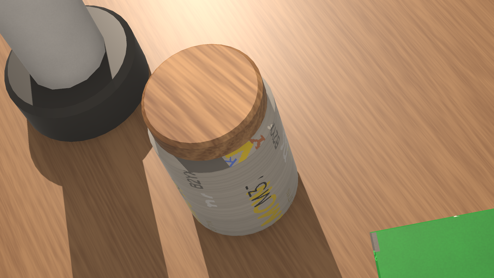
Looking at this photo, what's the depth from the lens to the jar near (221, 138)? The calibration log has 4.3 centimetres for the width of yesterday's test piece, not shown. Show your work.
Actual size ≈ 6.1 cm
Opposite edges: (168, 172), (277, 107)
Size in pixels = sqrt((277 - 168)^2 + (172 - 107)^2) = 127 px
Focal length ≈ 860 px
Distance from the camera = focal length * actual size / size in pixels = 860 * 6.1 / 127 = 41.3 cm
